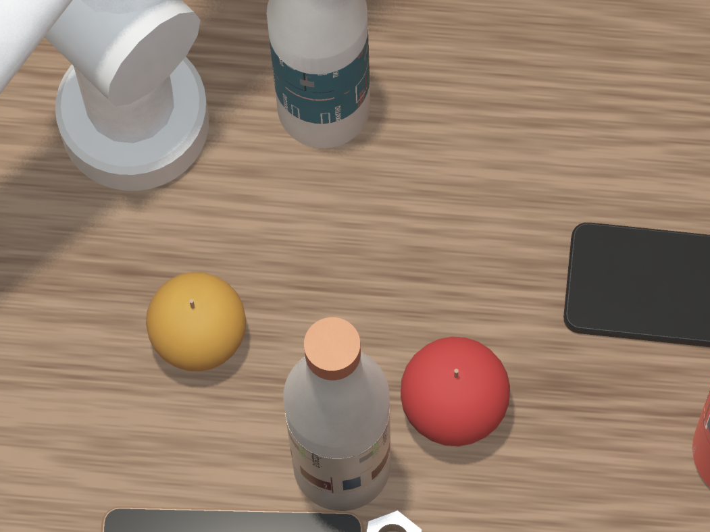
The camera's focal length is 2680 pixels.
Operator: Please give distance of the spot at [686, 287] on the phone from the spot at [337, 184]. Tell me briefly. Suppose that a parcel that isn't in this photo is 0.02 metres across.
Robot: Somewhere around 0.23 metres.
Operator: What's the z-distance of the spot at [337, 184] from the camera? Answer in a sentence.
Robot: The depth is 1.71 metres.
